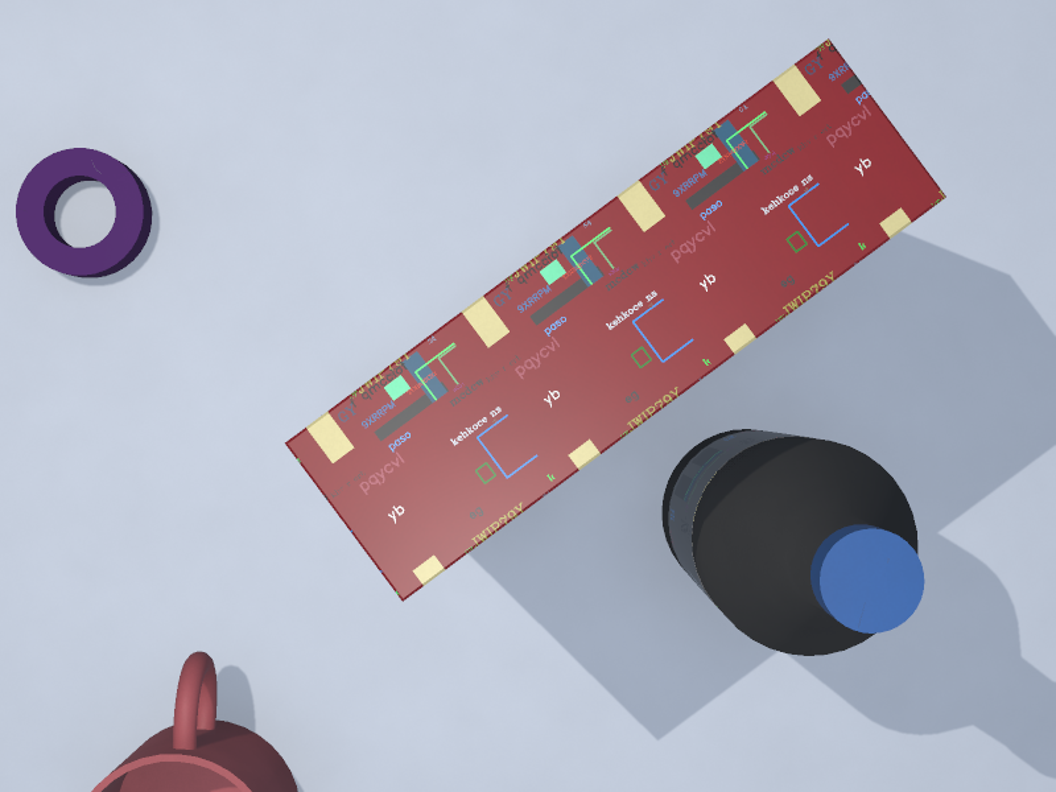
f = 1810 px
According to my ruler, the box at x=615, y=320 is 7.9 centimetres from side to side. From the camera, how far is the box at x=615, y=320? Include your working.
Real size ~ 7.9 cm, as given
Edges: (557, 241), (674, 398)
Size in pixels = sqrt((674 - 557)**2 + (398 - 241)**2) = 196 px
Distance from the camera = focal length * real size / size in pixels = 1810 * 7.9 / 196 = 73.0 cm
